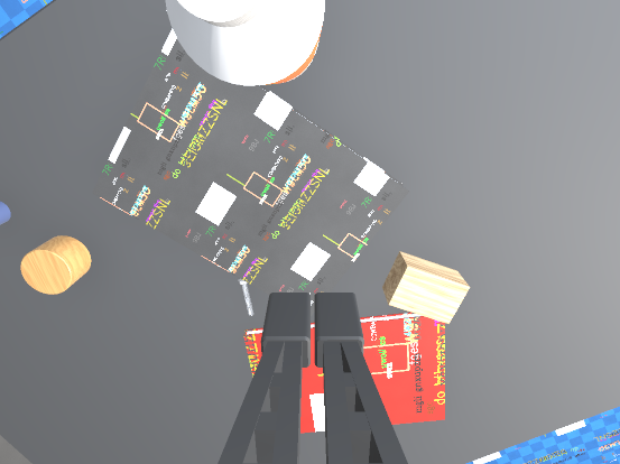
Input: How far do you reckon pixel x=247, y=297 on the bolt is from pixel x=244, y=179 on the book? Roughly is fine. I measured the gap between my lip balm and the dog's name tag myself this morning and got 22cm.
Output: 11cm
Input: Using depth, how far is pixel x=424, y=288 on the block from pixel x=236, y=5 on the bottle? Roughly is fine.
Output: 26cm
